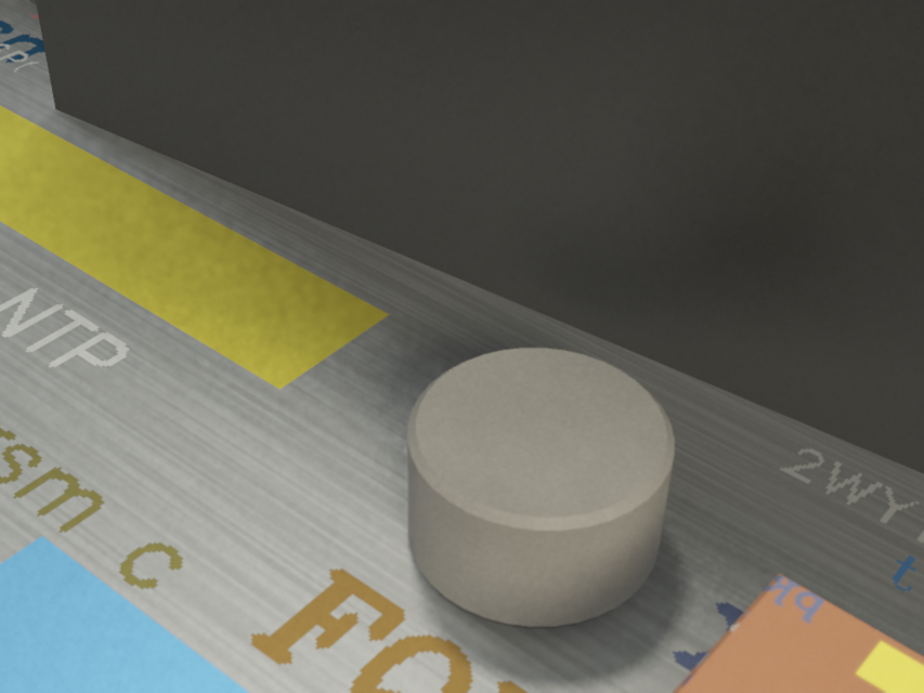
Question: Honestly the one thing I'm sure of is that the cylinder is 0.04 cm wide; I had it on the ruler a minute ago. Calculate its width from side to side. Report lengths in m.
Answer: 0.04 cm can't be right. It looks like about 0.04 m.

